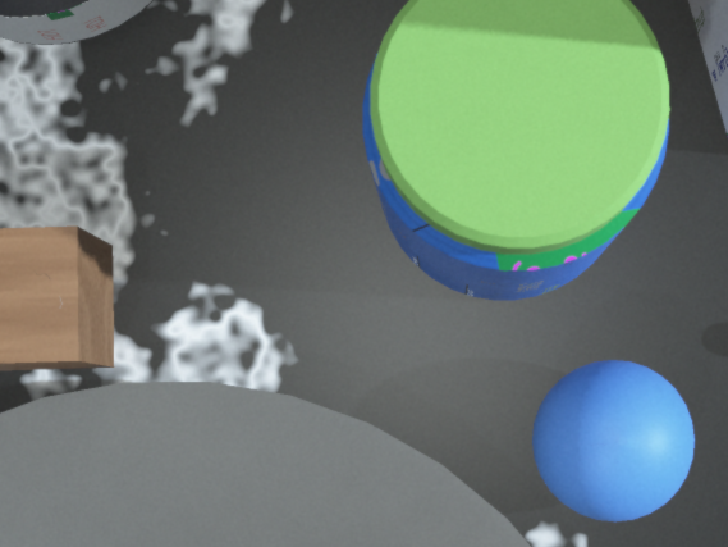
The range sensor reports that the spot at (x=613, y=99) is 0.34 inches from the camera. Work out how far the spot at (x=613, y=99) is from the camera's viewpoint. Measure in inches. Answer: That 0.34 inches doesn't fit this picture. I'd estimate 11.4 inches.
